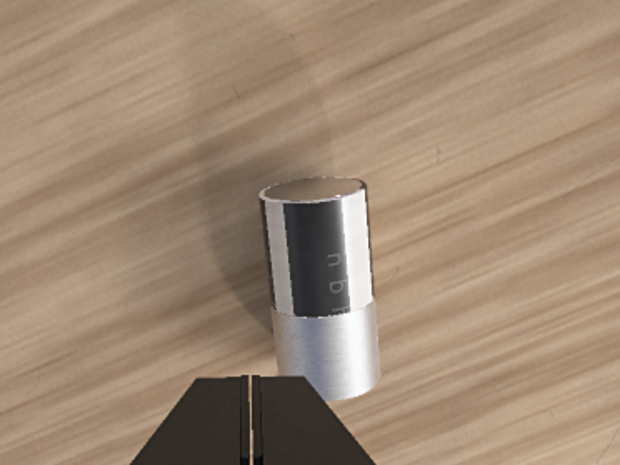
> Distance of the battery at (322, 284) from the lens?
~18.7 cm
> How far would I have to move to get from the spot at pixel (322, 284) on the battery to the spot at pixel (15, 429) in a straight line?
~9.9 cm
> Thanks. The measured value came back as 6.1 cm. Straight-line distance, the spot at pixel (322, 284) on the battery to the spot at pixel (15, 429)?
6.1 cm
